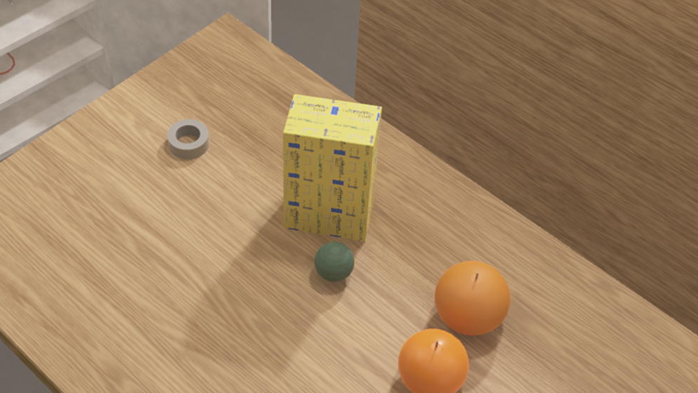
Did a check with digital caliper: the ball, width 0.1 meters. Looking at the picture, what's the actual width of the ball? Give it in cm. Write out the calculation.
Real size ≈ 10.0 cm (given)
No estimate is needed, so the answer is 10.0 cm.
